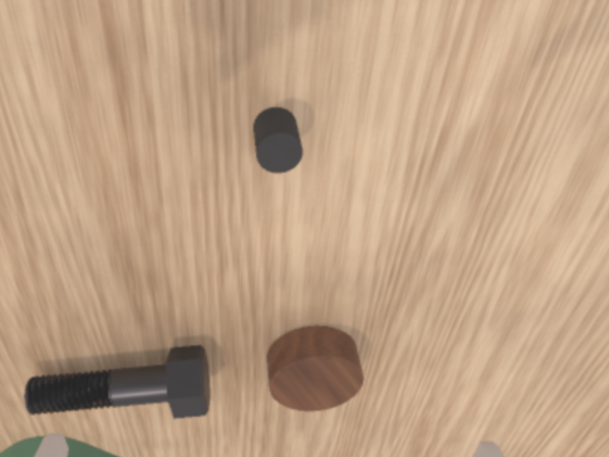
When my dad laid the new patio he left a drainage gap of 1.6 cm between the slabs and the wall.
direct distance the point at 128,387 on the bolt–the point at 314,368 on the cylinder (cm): 9
